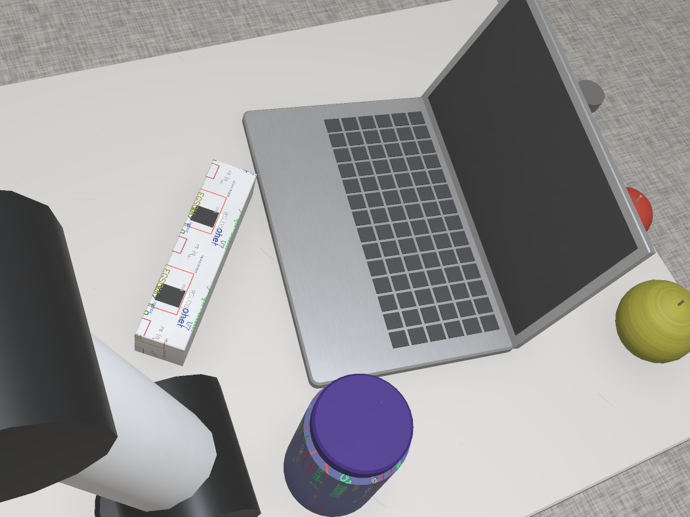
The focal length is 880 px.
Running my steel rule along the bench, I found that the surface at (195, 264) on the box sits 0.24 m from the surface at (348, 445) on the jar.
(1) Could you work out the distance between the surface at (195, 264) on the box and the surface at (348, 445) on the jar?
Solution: 0.24 m
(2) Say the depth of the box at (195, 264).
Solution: about 0.784 m
